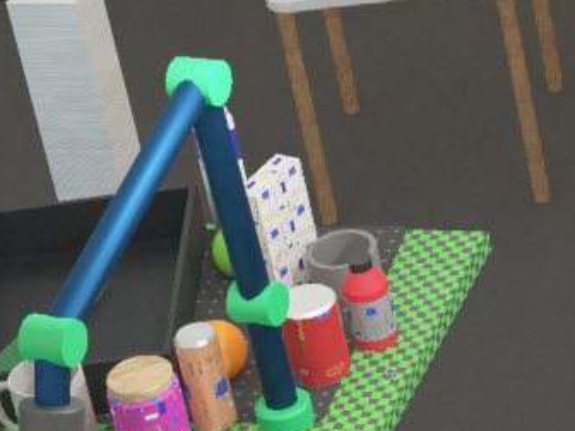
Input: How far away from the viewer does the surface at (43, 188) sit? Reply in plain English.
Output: The surface at (43, 188) is at a depth of 24.1 feet.
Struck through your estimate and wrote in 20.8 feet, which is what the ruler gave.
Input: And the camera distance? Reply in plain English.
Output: Along the camera's viewing axis, the surface at (43, 188) is 20.8 feet out.
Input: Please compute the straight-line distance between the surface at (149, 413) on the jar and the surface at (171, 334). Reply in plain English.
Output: Between the surface at (149, 413) on the jar and the surface at (171, 334), the distance is 0.5 feet.
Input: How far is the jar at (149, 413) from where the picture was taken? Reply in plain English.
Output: The range from the camera to the jar at (149, 413) is 13.5 feet.
